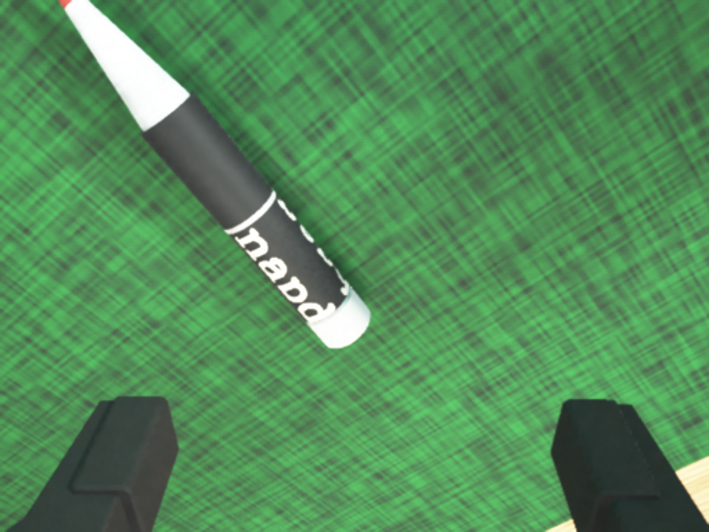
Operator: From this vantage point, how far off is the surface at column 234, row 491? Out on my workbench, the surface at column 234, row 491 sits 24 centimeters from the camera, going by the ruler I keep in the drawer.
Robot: 24 centimeters
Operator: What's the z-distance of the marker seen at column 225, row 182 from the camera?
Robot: ~15 centimeters
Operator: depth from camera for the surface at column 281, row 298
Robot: ~19 centimeters
